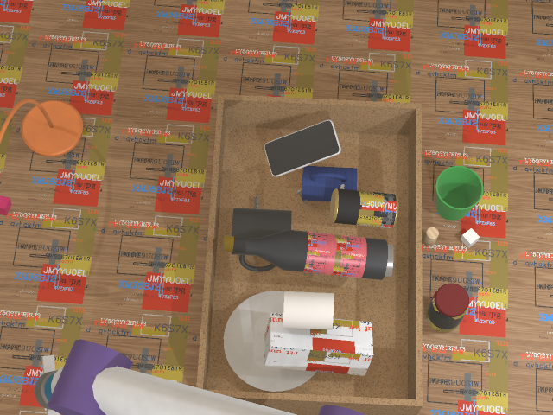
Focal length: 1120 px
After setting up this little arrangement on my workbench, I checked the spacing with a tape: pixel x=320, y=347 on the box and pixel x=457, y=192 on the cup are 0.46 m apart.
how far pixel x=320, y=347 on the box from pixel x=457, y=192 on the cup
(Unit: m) It comes to 0.46 m.
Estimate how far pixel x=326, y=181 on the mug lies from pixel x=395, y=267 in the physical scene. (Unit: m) 0.21 m
